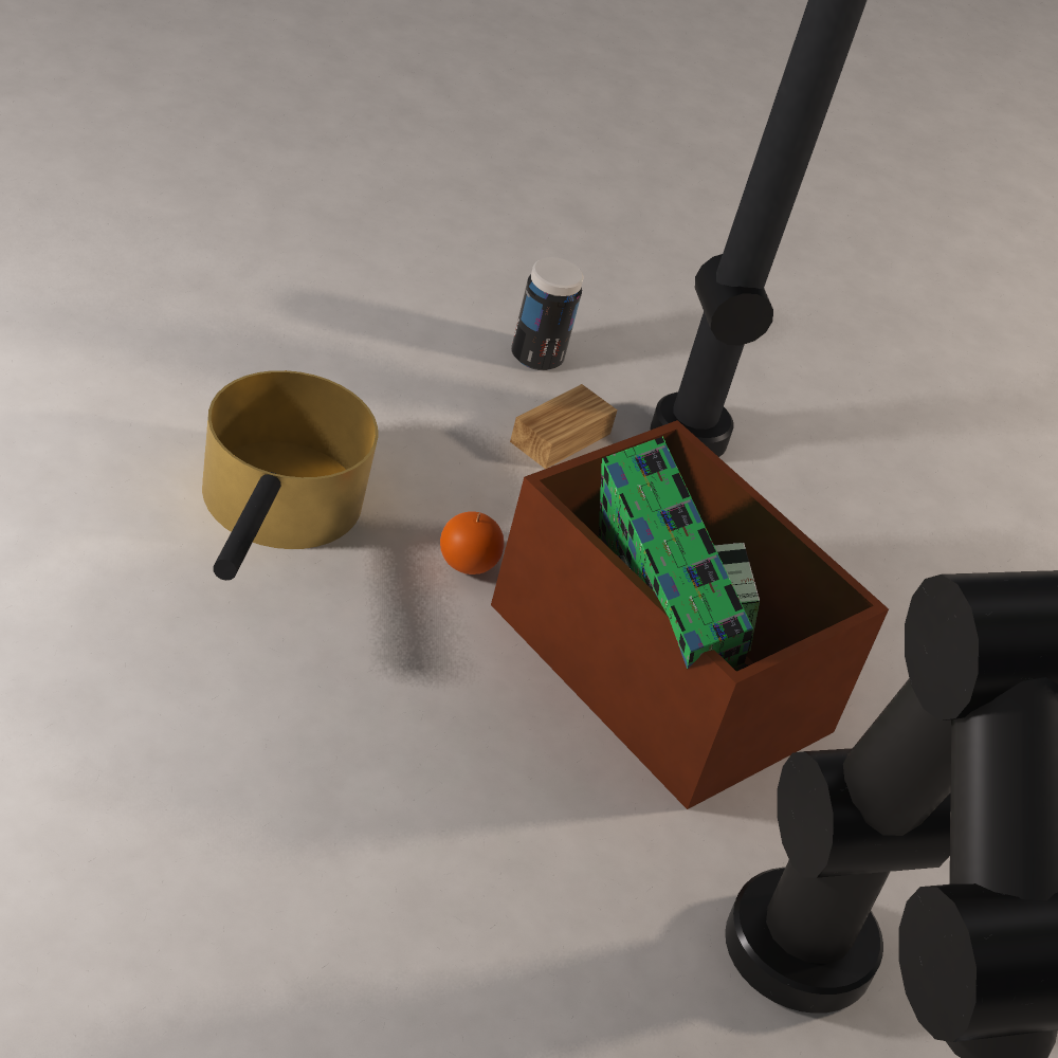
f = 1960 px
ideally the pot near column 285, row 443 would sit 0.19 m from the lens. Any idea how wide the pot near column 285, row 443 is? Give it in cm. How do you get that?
Depth: about 195.0 cm
Opposite edges: (203, 471), (366, 484)
Apparent size = sqrt((366 - 203)^2 + (484 - 471)^2) = 164 px
True size = depth * apparent size / focal length = 195.0 * 164 / 1960 = 16.3 cm
